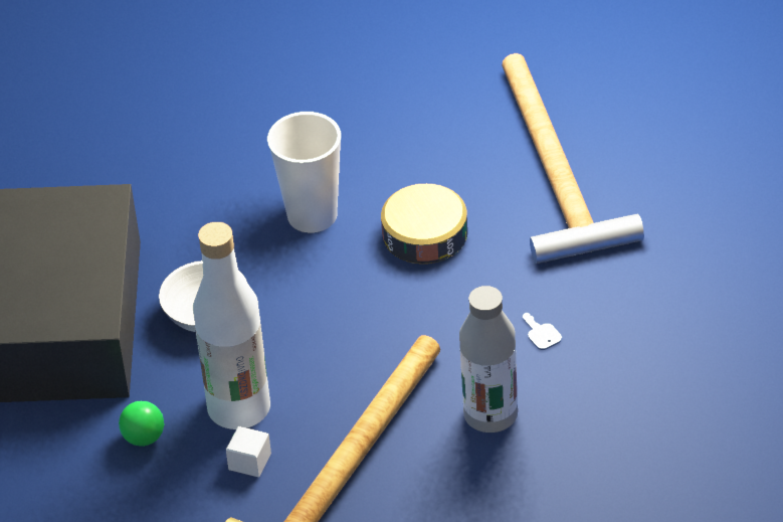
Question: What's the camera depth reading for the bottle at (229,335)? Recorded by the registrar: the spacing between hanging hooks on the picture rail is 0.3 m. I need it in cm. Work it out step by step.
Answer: Real size ≈ 5.9 cm
Edge pixels: (196, 329), (260, 320)
Size in pixels = √((260 - 196)² + (329 - 320)²) = 65 px
Focal length ≈ 3120 px
Distance from the camera = focal length · real size / size in pixels = 3120 · 5.9 / 65 = 283.2 cm
